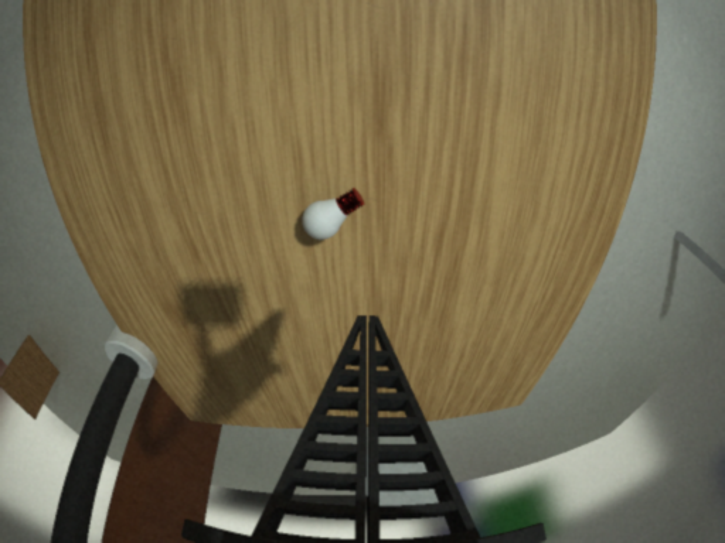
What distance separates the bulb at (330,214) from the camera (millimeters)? 226 millimeters.
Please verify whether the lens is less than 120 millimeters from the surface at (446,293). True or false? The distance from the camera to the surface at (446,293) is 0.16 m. False.
